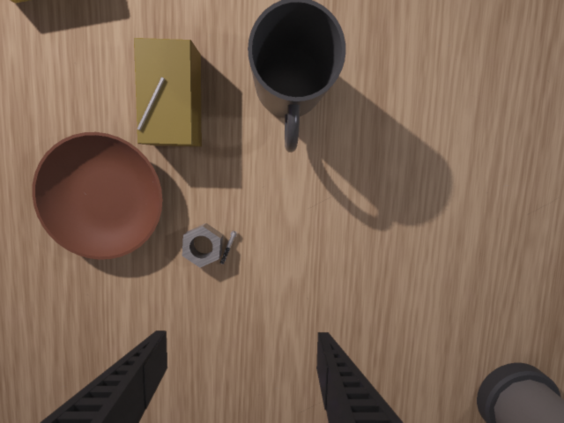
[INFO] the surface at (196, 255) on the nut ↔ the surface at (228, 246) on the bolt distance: 1.4 in.
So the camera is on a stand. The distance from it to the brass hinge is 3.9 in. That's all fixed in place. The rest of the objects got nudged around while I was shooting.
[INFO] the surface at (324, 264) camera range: 15.6 in.
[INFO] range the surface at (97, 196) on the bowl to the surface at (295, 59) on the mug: 9.9 in.
